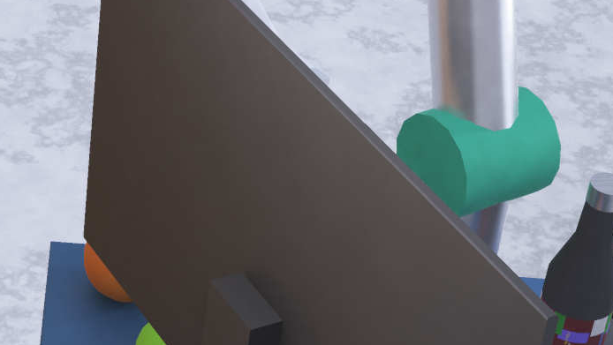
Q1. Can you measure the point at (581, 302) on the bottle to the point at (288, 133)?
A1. around 0.44m

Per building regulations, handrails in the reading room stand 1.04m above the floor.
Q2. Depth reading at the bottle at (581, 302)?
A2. around 1.61m

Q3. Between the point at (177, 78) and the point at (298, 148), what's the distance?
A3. around 0.16m

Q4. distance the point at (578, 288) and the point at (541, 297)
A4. around 0.05m

